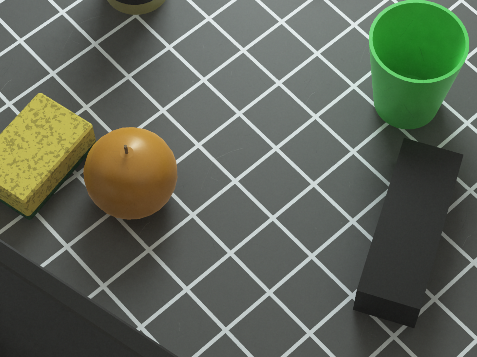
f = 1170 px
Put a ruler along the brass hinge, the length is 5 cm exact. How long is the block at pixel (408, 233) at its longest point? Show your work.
Distance from the camera ≈ 93.1 cm
Endpoints: (382, 318), (434, 146)
Apparent span = √((434 - 382)² + (318 - 146)²) = 180 px
True span = distance from the camera × apparent span / focal length = 93.1 × 180 / 1170 = 14.3 cm
